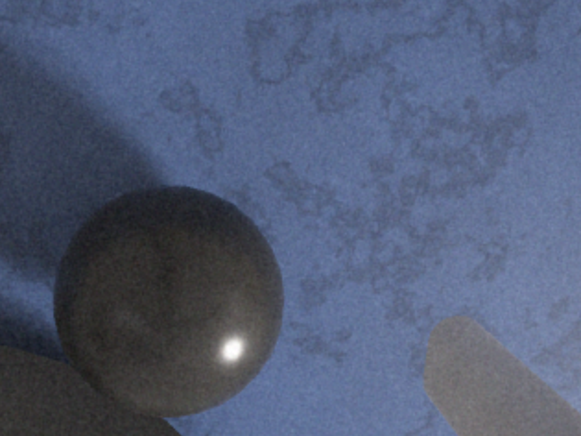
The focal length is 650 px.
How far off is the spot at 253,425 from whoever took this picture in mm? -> 242
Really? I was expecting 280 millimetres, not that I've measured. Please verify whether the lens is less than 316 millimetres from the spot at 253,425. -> Yes
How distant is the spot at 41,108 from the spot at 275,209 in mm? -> 82
